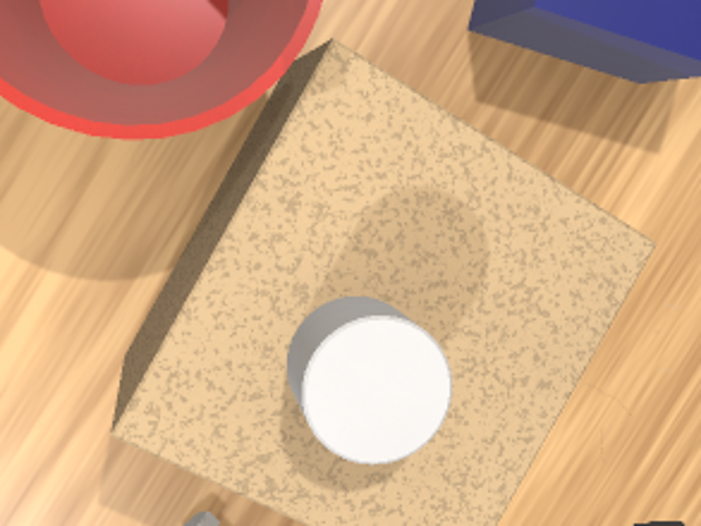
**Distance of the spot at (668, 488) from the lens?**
0.368 m from the camera.

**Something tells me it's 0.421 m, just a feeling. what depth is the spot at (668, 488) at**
Depth: 0.368 m.

